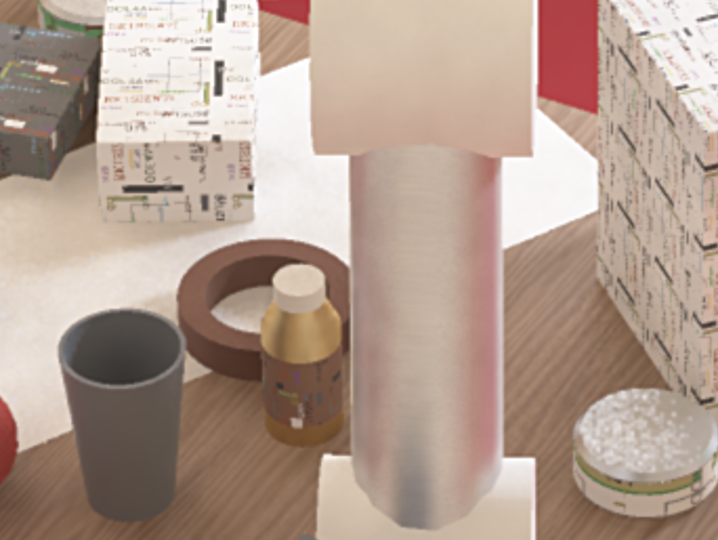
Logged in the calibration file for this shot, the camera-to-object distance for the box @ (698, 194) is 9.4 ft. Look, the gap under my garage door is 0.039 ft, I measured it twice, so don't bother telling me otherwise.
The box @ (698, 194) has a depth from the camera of 9.4 ft.
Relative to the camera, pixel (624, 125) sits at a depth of 9.7 ft.
